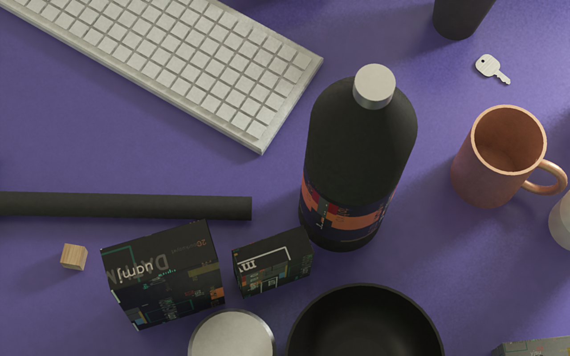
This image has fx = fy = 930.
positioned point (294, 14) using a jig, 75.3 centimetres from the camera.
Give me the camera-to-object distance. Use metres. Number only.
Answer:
0.753
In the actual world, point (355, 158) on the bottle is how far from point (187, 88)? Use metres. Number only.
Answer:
0.232
